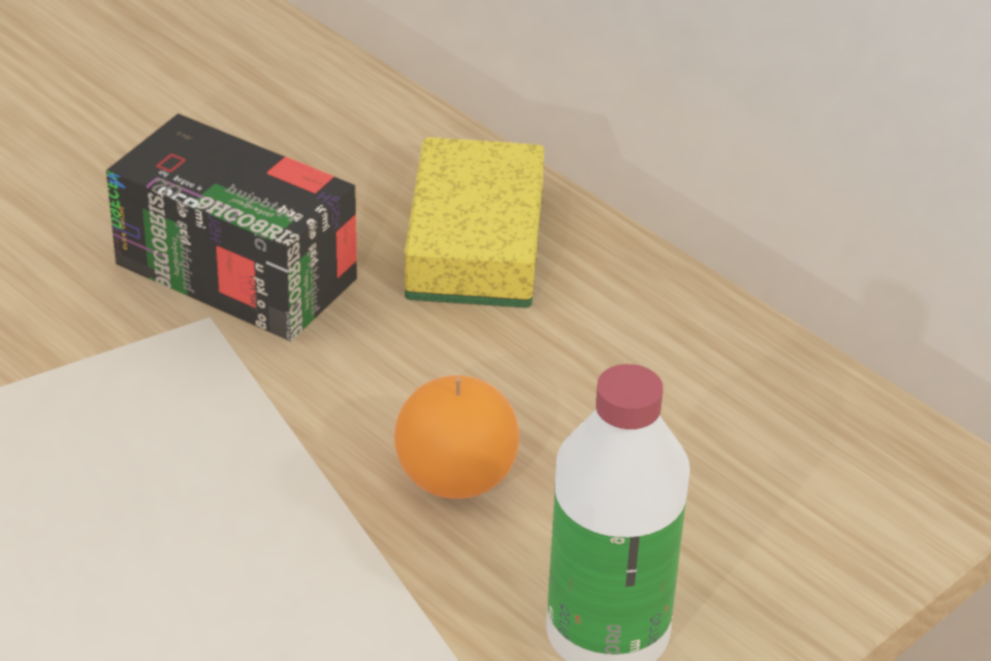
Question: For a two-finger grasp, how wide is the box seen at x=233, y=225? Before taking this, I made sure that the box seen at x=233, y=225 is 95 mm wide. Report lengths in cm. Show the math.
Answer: True span ~ 9.5 cm (as stated)
Answer: 9.5 cm
